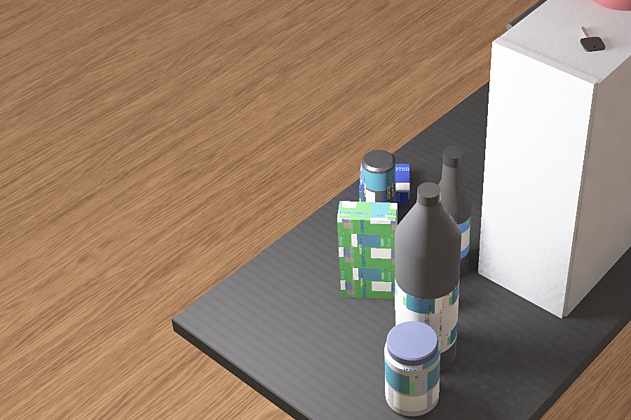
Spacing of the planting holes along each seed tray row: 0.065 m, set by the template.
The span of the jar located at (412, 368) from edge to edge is 0.07 m.
